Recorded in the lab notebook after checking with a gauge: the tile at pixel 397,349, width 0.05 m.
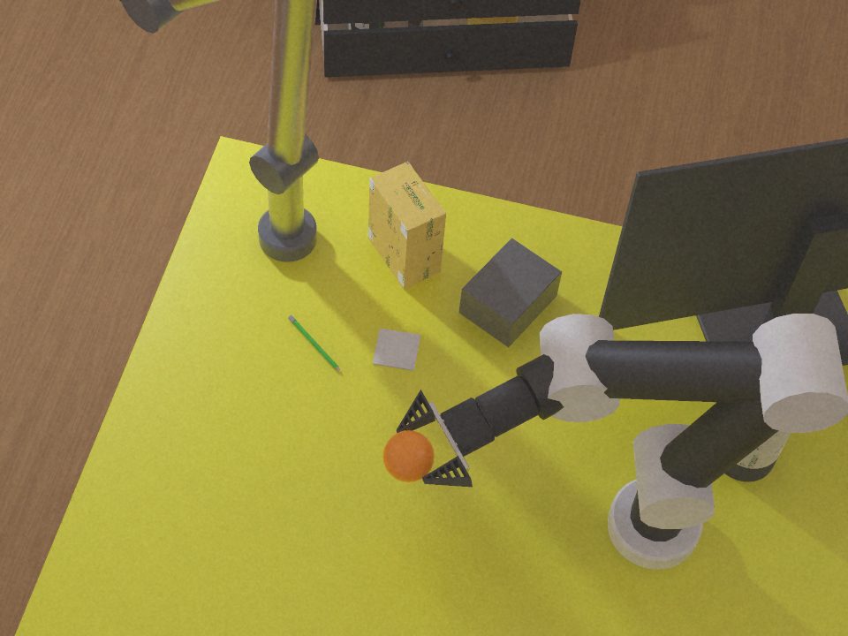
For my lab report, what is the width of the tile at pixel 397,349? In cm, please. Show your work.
True size ~ 5.0 cm, as given
There's nothing to calculate: the width is 5.0 cm.
